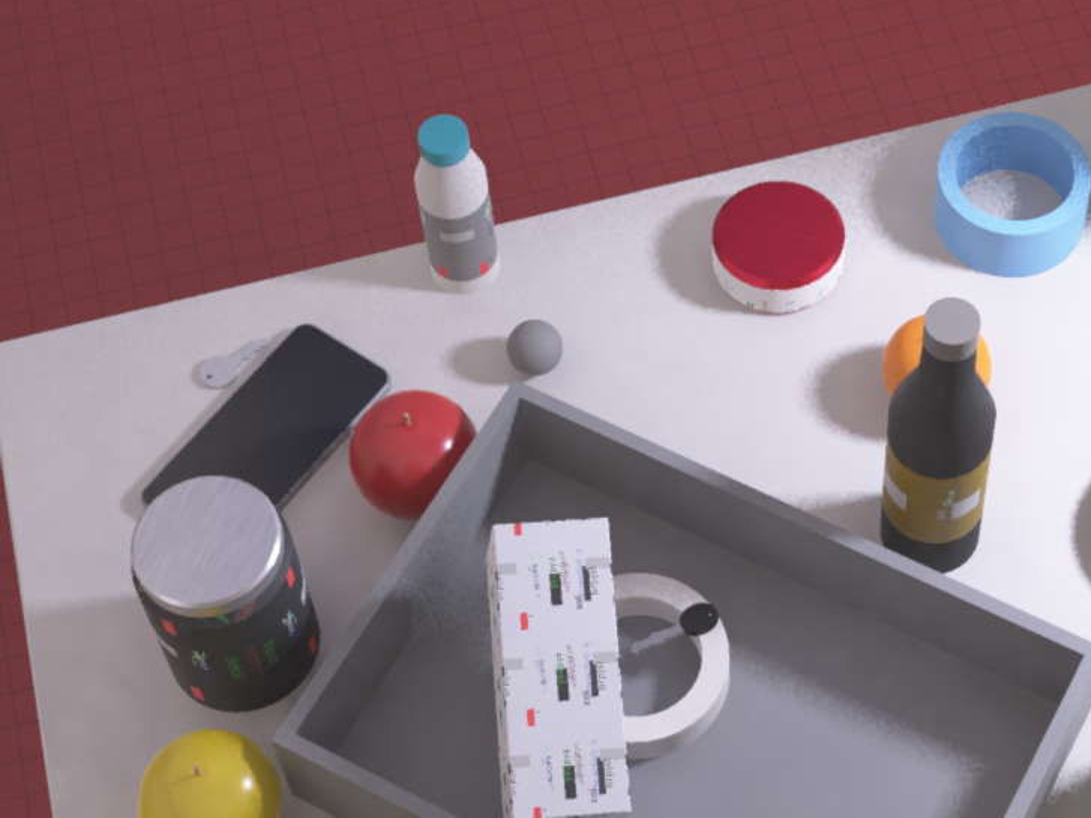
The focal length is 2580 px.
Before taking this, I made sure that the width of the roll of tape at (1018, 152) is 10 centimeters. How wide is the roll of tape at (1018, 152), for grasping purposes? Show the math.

Actual size = 10.0 cm, as given
No estimate is needed, so the answer is 10.0 cm.
